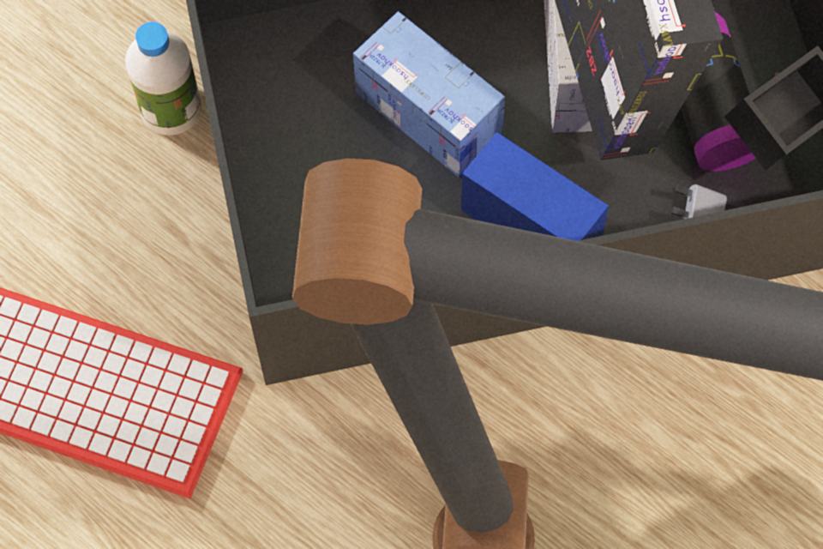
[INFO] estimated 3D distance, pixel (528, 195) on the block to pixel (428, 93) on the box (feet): 0.5
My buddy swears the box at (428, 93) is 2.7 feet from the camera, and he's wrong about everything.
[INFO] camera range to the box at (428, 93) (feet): 5.8
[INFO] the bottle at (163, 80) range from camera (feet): 5.7
